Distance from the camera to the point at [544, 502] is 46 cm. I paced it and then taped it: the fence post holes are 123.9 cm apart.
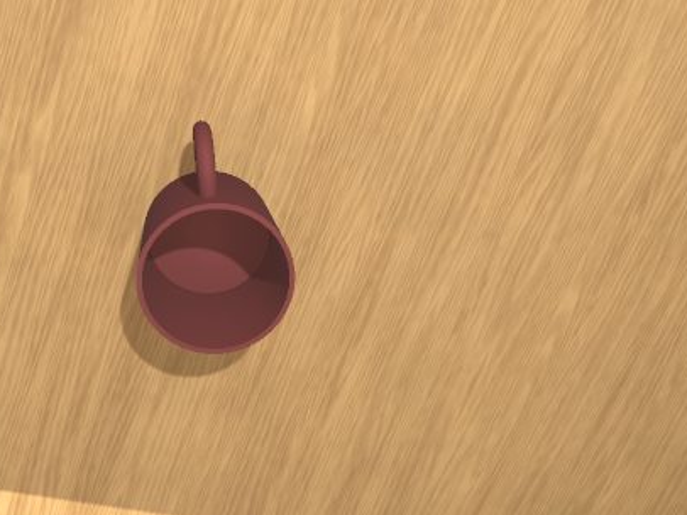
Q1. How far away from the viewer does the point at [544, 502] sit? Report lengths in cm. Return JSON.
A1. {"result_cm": 46}

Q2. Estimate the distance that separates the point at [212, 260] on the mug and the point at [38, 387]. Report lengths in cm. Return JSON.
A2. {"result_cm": 11.5}

